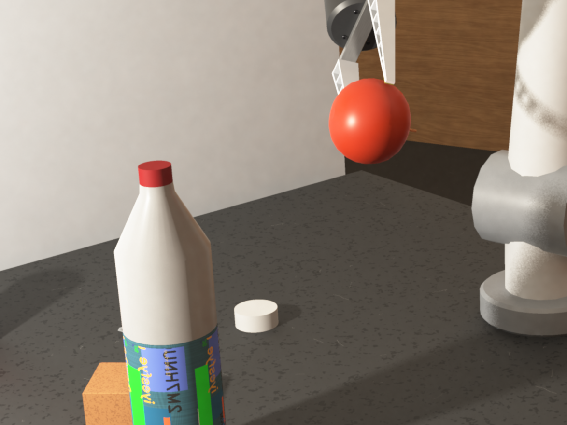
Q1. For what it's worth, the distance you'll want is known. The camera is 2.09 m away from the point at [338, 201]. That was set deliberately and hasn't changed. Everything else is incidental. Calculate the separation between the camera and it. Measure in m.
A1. 2.09

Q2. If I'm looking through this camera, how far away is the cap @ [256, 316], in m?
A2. 1.64

